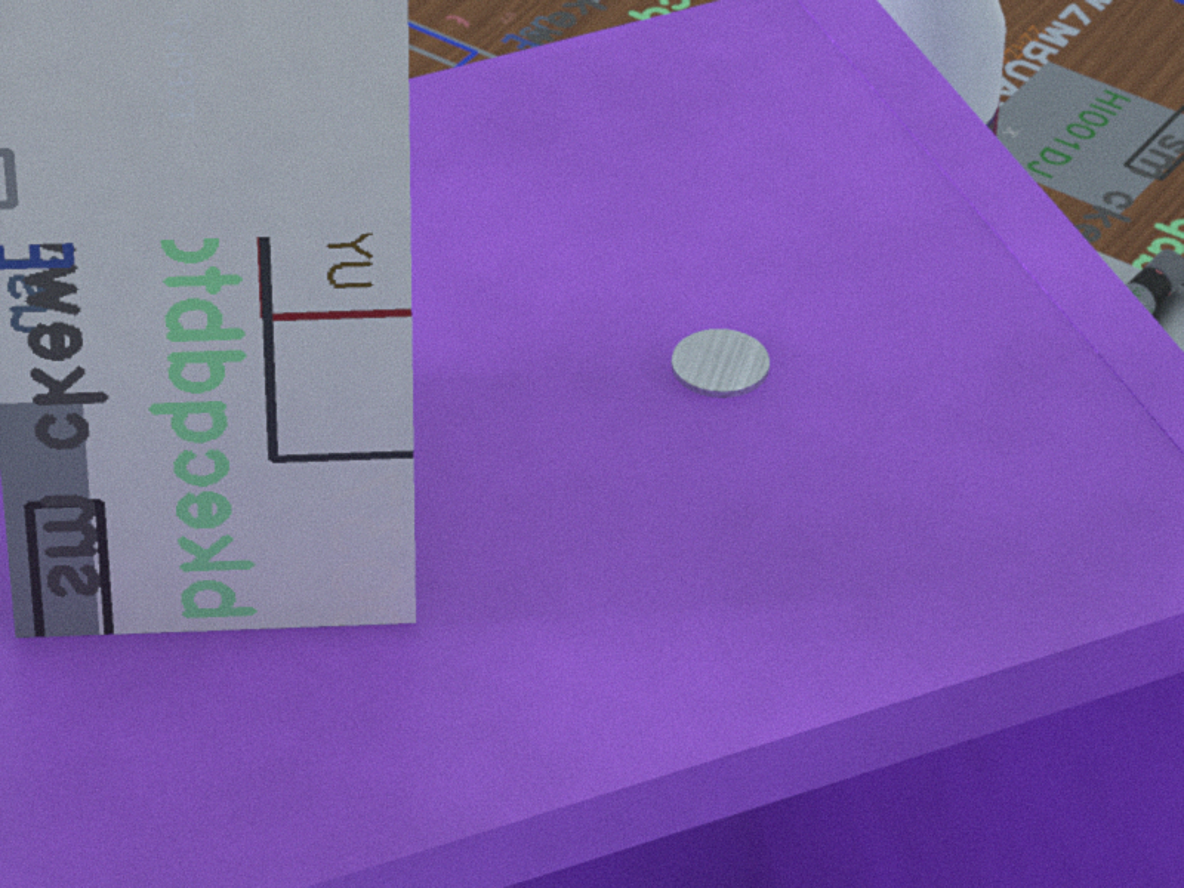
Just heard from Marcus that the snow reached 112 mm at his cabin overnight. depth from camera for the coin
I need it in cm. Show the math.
Actual size: about 1.9 cm
Edges: (672, 363), (768, 363)
Size in pixels = 768 - 672 = 96 px
Focal length: about 4630 px
Distance from the camera = focal length * actual size / size in pixels = 4630 * 1.9 / 96 = 91.6 cm
